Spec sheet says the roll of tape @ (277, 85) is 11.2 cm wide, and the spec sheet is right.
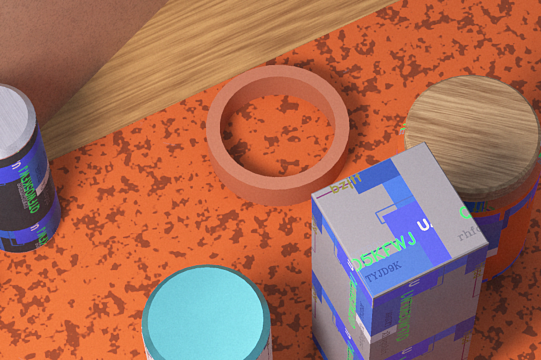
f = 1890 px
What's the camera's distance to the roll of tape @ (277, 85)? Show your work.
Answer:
True span = 11.2 cm (given)
Opposite edges: (206, 135), (349, 135)
Span in the image = 349 - 206 = 143 px
Depth = focal length × true span / span in the image = 1890 × 11.2 / 143 = 148.0 cm
